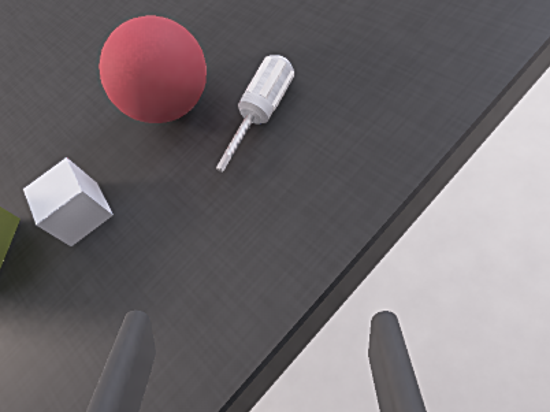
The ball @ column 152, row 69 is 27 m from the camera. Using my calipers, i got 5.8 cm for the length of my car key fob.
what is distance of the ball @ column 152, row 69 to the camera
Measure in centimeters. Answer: It looks closer to 27 cm, so I'd double-check that 27 m.
